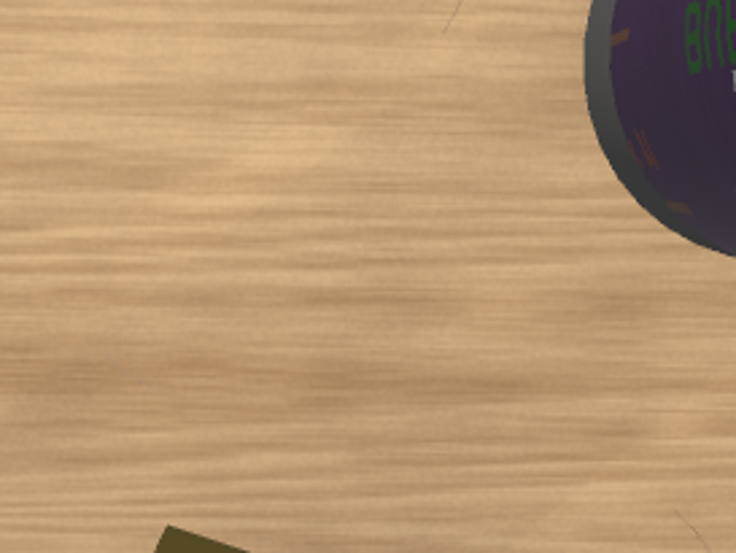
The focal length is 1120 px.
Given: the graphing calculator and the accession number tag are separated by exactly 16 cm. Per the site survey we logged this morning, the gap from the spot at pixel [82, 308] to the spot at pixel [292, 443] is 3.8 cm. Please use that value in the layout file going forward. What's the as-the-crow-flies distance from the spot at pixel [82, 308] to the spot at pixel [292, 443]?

3.8 cm

